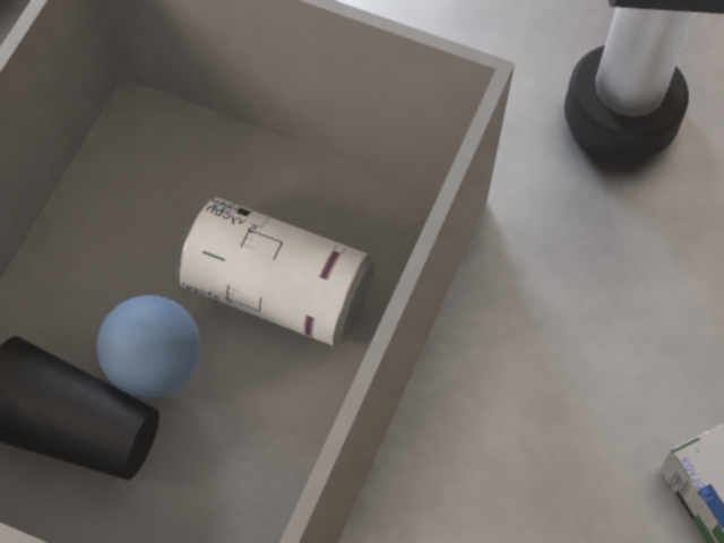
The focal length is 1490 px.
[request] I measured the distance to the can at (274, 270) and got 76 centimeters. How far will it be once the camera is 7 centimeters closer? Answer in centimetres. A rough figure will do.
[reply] 69 centimeters
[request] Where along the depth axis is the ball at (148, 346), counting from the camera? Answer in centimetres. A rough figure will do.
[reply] About 72 centimeters
